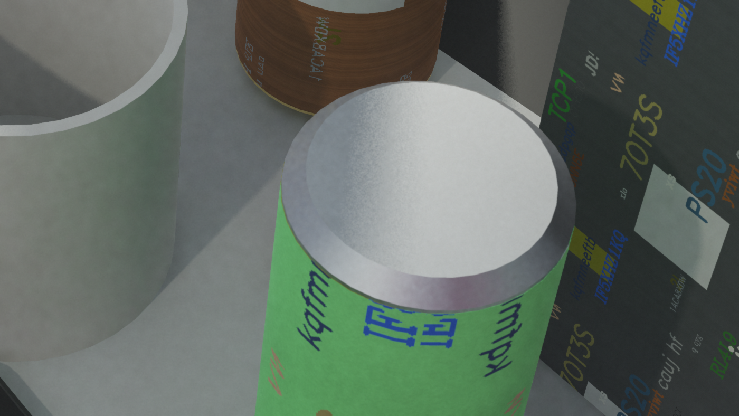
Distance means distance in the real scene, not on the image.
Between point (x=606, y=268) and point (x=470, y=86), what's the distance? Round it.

4 inches

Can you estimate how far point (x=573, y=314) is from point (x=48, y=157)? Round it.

5 inches

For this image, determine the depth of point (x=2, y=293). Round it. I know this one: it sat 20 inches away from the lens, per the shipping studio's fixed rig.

20 inches

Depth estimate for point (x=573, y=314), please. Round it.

21 inches

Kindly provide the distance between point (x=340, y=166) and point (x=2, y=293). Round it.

5 inches

